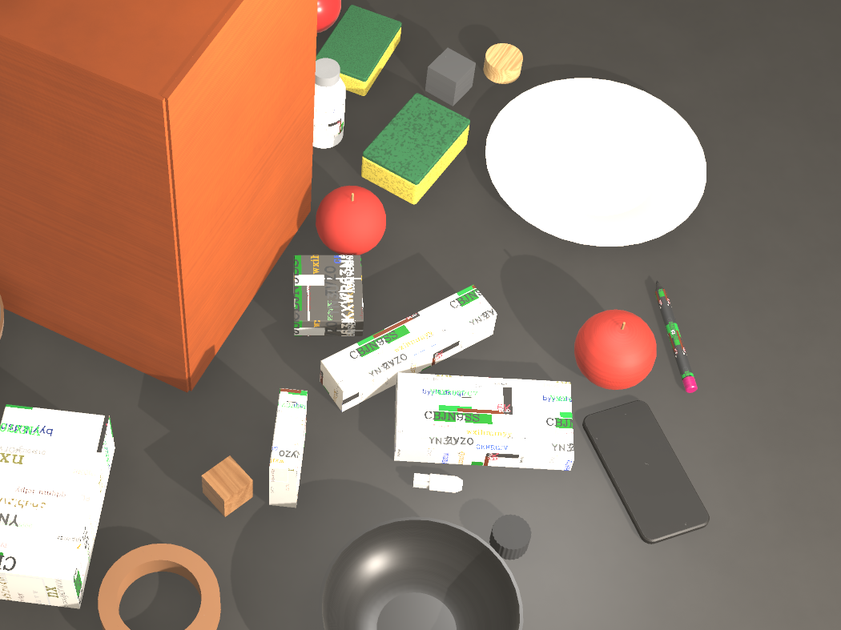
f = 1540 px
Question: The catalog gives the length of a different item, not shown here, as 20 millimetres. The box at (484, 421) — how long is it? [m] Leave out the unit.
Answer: 0.17

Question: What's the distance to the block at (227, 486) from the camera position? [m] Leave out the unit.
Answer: 1.43

